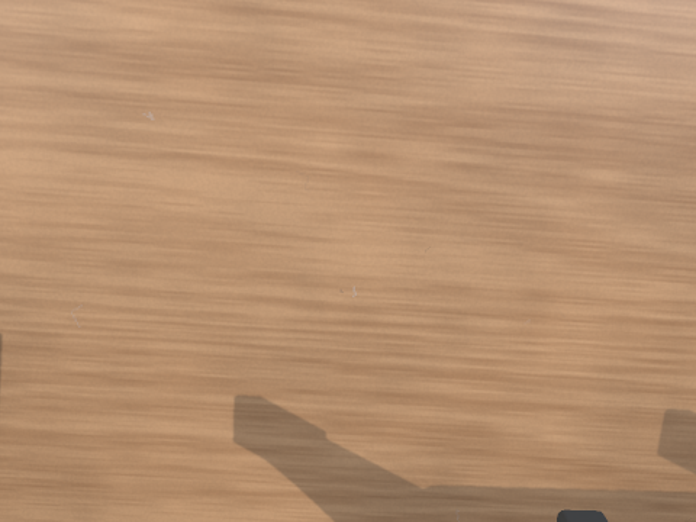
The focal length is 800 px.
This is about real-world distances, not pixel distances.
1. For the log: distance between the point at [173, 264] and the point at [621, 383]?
126 millimetres
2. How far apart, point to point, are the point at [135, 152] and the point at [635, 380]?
147 millimetres
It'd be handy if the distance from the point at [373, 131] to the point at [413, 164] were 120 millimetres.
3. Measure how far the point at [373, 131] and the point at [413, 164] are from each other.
13 millimetres
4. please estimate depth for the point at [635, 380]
224 millimetres
